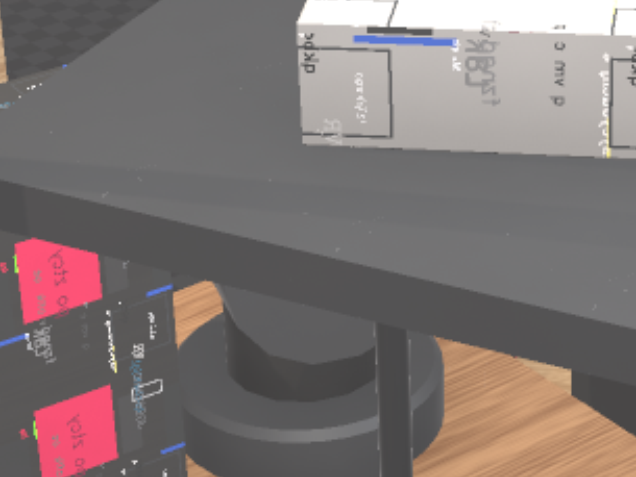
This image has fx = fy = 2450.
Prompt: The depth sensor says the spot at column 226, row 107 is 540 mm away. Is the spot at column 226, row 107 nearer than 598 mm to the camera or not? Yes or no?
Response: yes

